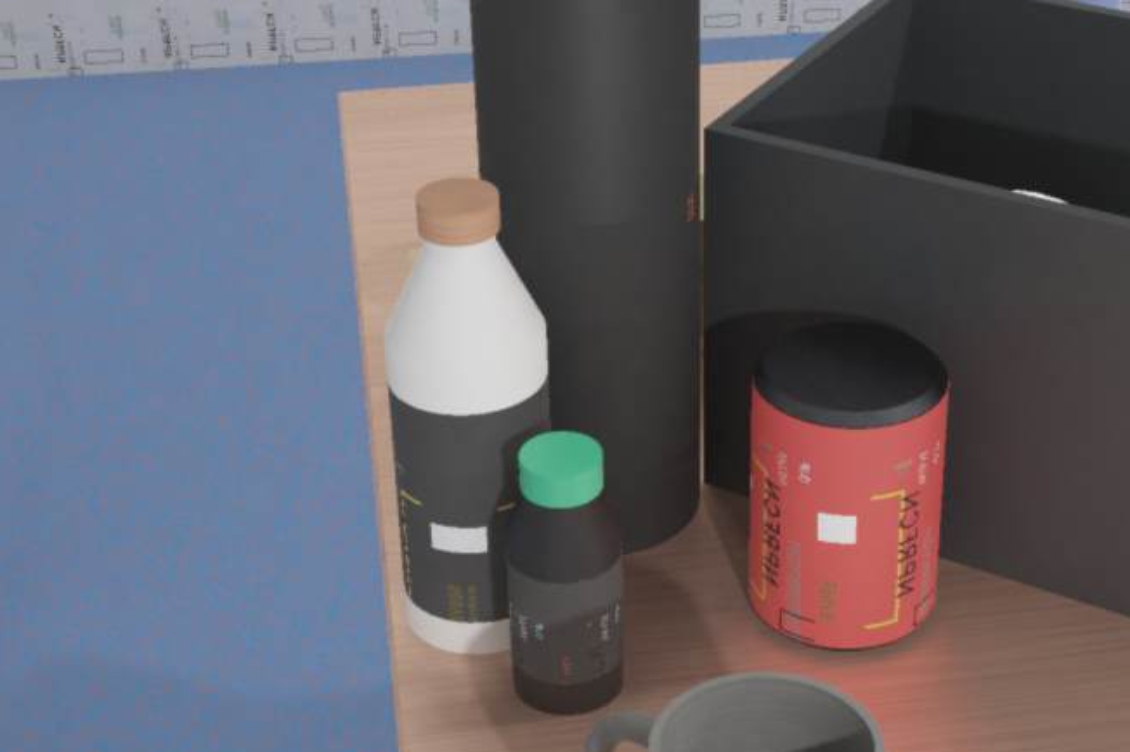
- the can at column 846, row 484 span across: 0.071 m
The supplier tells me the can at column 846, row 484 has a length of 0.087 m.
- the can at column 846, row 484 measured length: 0.087 m
